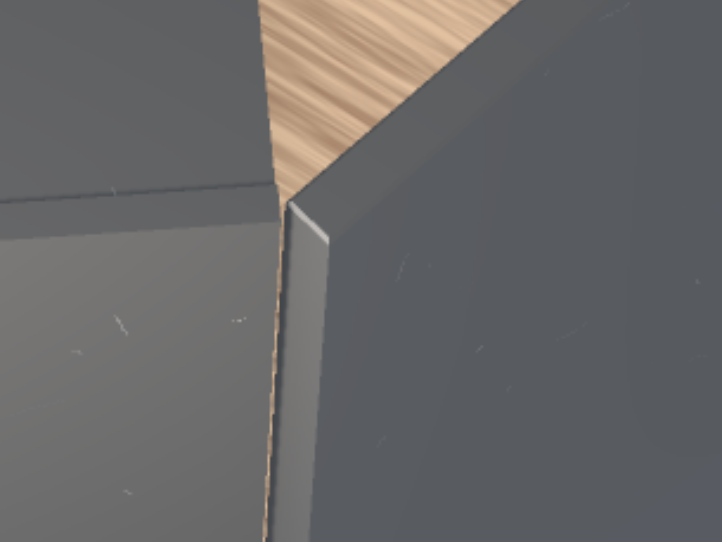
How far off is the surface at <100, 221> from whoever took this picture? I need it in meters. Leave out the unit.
1.86
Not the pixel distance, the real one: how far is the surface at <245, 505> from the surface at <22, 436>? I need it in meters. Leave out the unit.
0.07
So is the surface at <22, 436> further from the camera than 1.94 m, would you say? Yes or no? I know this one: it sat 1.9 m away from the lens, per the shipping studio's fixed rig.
No.
